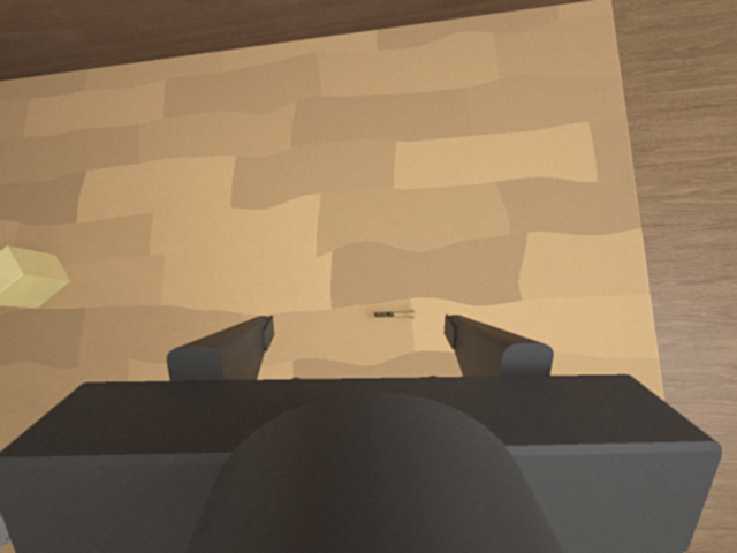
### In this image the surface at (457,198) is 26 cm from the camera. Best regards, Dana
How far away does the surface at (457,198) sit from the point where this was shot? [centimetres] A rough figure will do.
26 cm.

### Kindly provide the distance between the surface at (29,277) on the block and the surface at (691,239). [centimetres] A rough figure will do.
89 cm.

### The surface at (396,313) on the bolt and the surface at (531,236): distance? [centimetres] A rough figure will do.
10 cm.

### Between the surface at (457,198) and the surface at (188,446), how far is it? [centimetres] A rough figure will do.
24 cm.

